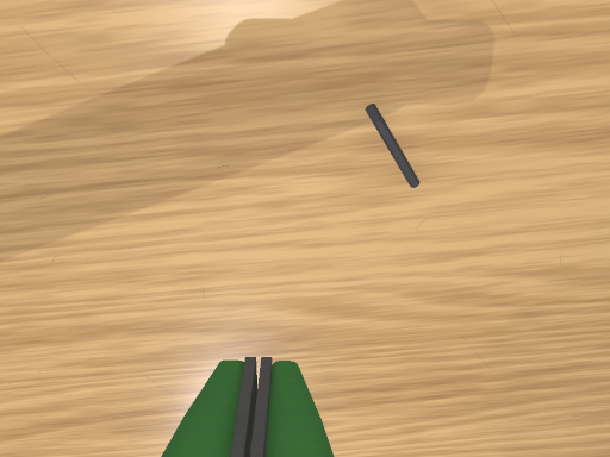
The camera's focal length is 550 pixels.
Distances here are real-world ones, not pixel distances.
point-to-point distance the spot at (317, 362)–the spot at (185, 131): 20 centimetres.
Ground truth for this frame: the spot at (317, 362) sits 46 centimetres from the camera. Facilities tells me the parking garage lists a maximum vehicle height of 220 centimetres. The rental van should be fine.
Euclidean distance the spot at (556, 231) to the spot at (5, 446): 51 centimetres.
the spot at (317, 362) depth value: 46 centimetres.
